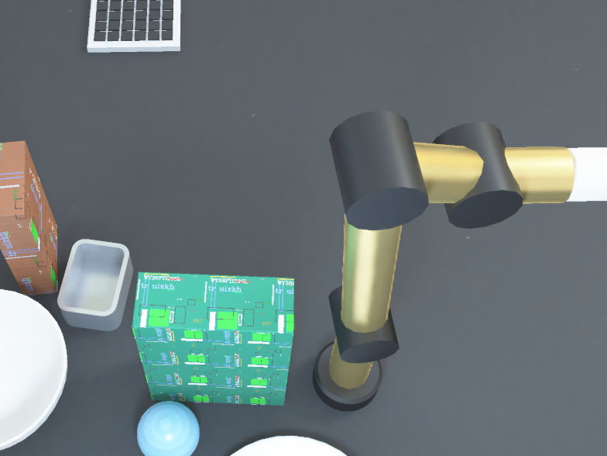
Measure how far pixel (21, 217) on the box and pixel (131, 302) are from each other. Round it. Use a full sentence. Measured in 3D, the distance from pixel (21, 217) on the box to pixel (131, 302) is 21 cm.
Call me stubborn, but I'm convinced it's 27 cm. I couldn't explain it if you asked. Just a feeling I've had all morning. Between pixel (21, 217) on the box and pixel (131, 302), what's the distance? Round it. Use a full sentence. From pixel (21, 217) on the box to pixel (131, 302) it is 21 cm.
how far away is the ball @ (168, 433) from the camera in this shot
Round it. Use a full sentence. In camera coordinates, the ball @ (168, 433) has a depth of 90 cm.
